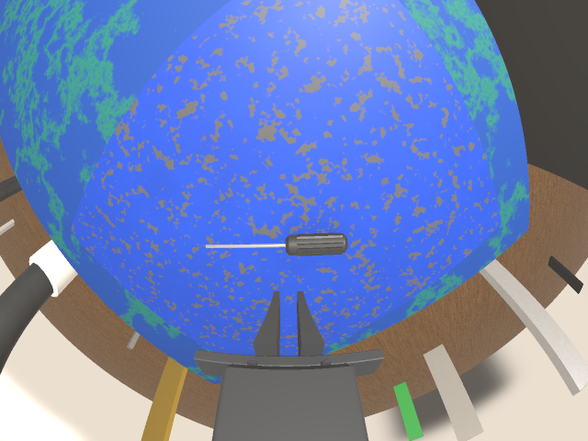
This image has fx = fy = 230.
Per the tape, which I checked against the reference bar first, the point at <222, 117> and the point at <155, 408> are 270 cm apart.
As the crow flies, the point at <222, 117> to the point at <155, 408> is 270 cm.
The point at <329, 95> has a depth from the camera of 21 cm.
